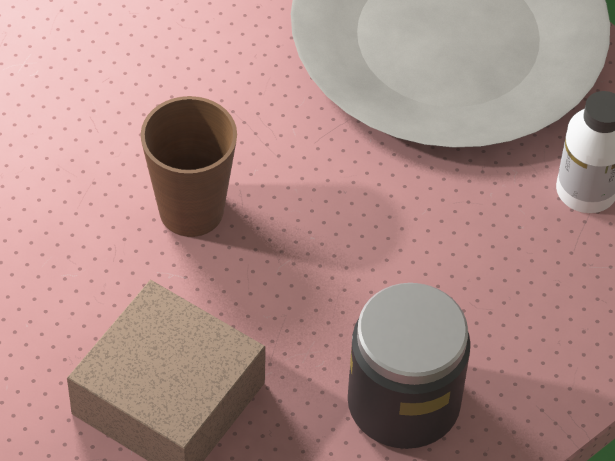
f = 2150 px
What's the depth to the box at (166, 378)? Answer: roughly 1.52 m
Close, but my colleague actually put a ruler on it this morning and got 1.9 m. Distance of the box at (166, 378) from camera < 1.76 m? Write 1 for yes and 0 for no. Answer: 0
